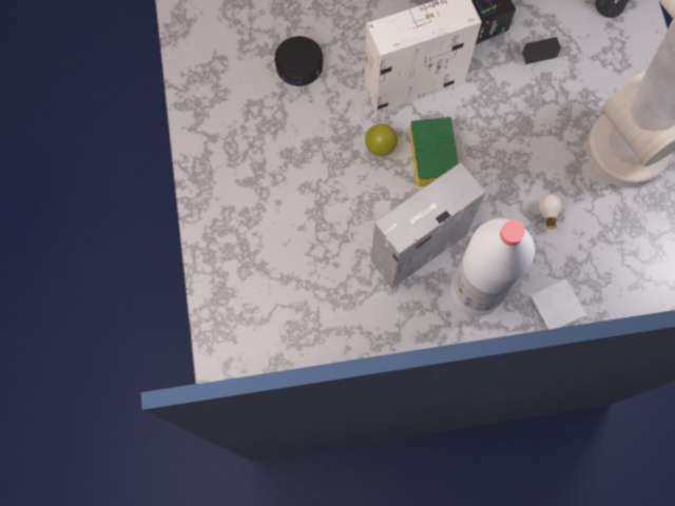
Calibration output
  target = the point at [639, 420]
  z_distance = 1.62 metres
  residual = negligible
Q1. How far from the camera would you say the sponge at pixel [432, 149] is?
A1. Approximately 1.06 metres

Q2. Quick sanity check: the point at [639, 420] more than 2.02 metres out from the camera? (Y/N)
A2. N

